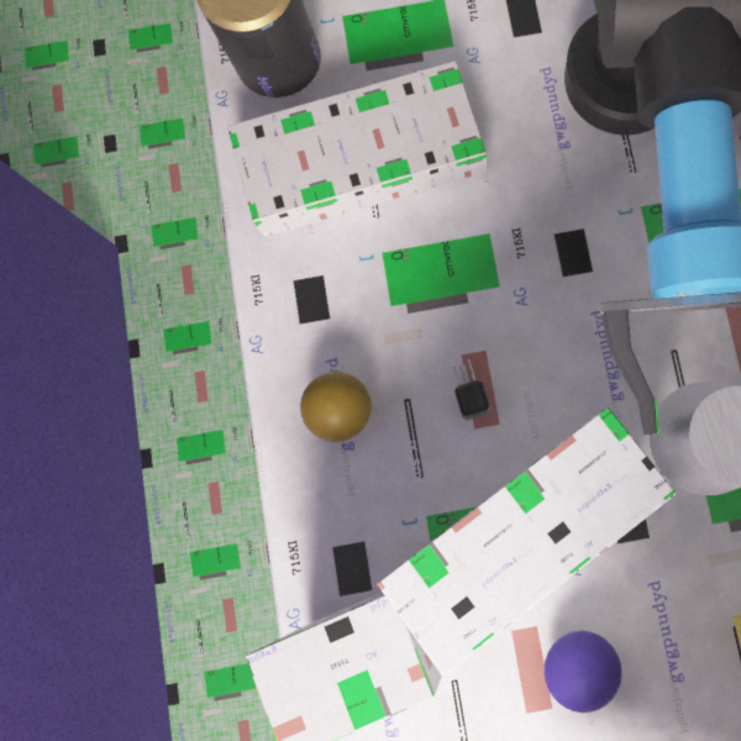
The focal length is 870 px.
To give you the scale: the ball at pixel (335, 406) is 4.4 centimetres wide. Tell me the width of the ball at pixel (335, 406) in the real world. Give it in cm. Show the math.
True size ~ 4.4 cm (from the question)
So the width is 4.4 cm.
